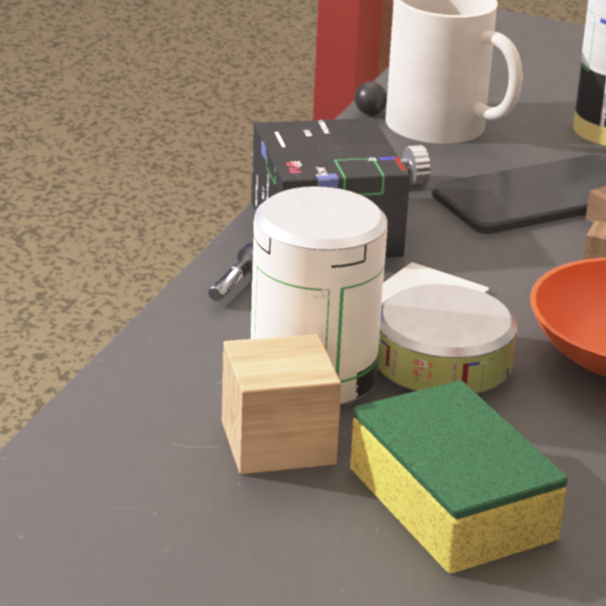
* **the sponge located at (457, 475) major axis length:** 11.4 centimeters
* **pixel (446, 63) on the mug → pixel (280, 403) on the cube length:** 46.6 centimeters
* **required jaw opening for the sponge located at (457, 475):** 7.9 centimeters
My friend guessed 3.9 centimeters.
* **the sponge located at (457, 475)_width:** 7.9 centimeters
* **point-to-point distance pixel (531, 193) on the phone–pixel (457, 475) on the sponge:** 42 centimeters
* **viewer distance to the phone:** 128.8 centimeters
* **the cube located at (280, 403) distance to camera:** 94.2 centimeters
